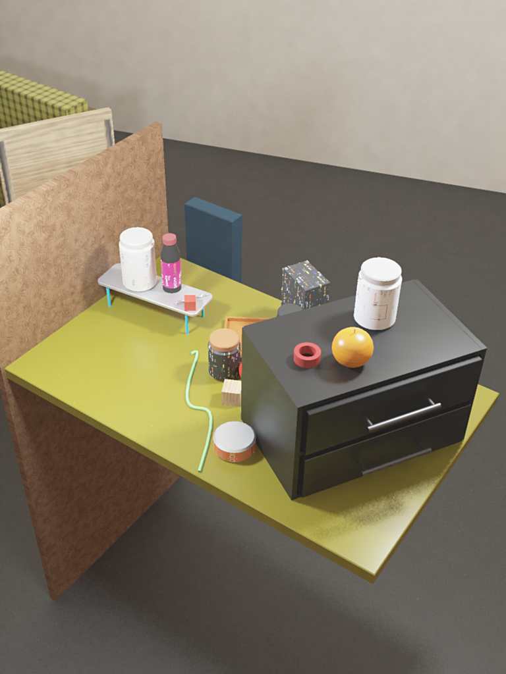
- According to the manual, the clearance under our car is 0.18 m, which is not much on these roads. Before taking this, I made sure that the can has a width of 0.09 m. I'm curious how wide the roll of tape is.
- 0.05 m wide.
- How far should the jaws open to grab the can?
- It's 0.09 m.
